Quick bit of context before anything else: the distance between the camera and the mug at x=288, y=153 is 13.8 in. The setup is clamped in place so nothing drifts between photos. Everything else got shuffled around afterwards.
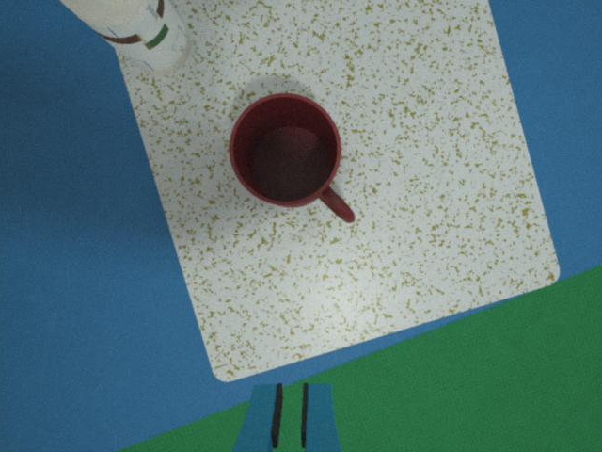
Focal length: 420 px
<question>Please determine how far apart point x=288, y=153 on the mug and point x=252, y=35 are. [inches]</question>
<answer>4</answer>
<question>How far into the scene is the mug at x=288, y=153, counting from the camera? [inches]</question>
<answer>13.8</answer>
